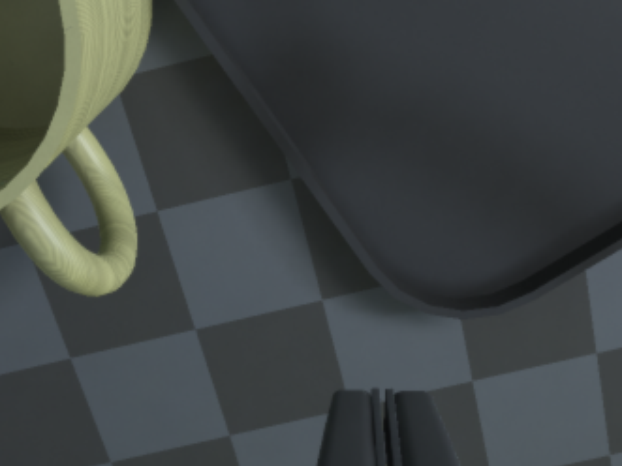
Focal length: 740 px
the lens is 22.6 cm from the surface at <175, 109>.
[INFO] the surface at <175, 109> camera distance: 22.6 cm.
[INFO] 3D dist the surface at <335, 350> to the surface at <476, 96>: 9.9 cm.
